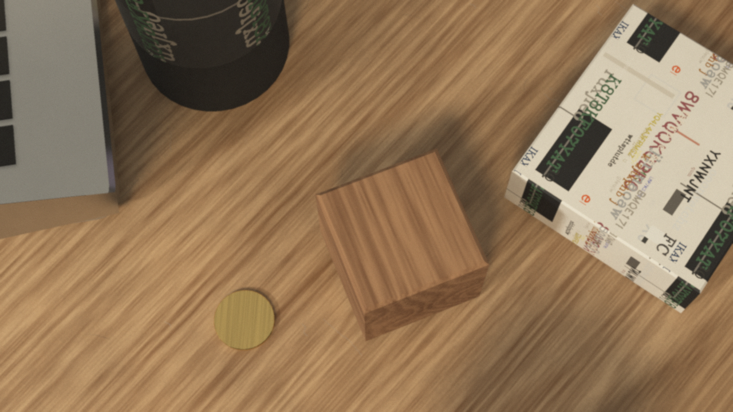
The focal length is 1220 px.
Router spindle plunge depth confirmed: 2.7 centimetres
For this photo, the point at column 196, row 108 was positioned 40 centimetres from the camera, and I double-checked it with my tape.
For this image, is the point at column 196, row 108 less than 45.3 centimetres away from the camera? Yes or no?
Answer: Yes.
